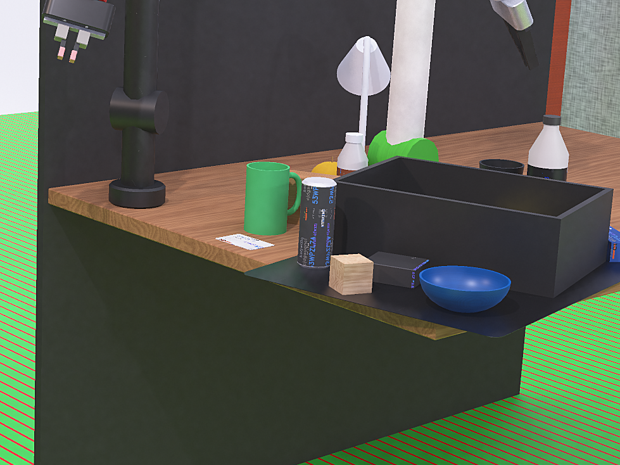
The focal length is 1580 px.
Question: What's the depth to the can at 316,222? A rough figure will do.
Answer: 238 cm.

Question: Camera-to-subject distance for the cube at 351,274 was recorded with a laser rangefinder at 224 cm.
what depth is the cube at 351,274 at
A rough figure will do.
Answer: 224 cm.

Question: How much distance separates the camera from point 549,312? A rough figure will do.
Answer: 222 cm.

